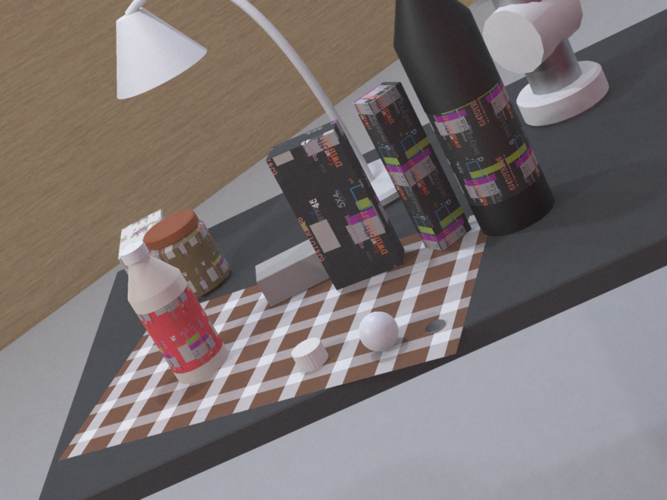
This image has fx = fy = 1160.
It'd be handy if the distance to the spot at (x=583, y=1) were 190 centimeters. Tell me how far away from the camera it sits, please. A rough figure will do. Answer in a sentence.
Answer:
The depth is 495 centimeters.
